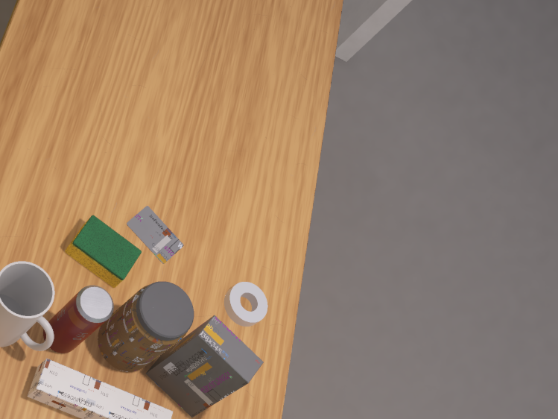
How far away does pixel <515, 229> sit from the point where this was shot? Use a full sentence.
Pixel <515, 229> is at a depth of 3.31 metres.

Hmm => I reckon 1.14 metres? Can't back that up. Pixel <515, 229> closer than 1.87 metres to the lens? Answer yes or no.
no

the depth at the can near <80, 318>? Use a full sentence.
The distance from the camera to the can near <80, 318> is 1.4 metres.

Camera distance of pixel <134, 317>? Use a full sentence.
The camera is separated from pixel <134, 317> by 1.44 metres.

